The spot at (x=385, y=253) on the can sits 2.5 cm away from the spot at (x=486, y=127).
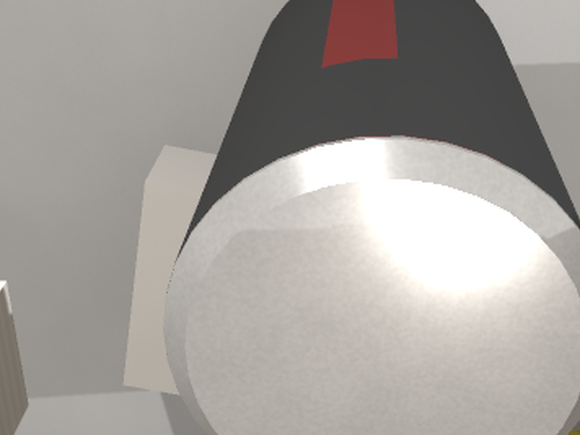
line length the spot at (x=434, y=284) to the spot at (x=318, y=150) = 2.4 cm.
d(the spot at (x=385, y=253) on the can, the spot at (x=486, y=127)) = 2.5 cm.
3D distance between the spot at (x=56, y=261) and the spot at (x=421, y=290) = 17.1 cm.
